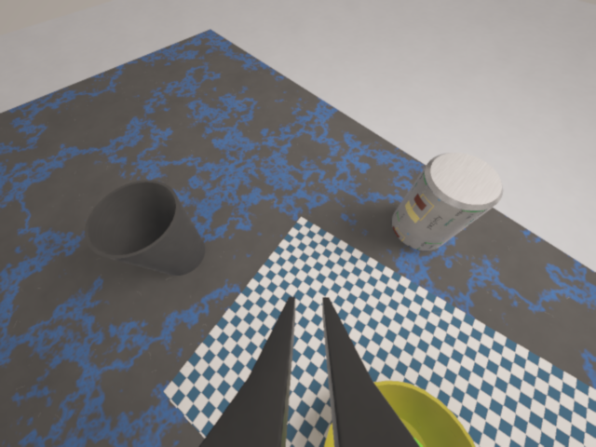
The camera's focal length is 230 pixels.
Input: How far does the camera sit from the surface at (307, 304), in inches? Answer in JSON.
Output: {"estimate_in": 11}
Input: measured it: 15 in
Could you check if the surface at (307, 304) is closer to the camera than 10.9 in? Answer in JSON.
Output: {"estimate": false}
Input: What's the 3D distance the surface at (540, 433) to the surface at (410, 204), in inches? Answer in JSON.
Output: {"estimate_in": 13.4}
